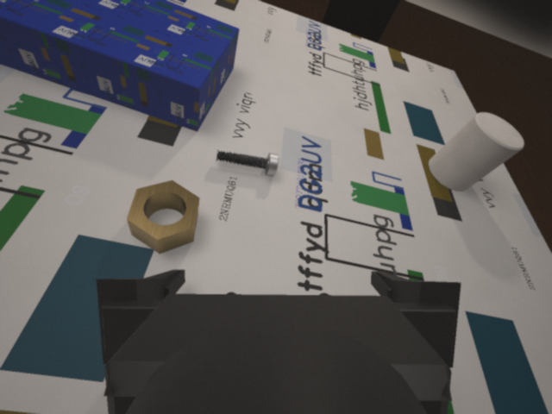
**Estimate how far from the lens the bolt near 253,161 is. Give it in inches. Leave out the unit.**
8.9

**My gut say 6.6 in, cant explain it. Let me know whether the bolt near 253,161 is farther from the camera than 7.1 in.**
yep

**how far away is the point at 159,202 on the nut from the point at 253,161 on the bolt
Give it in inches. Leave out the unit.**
3.1

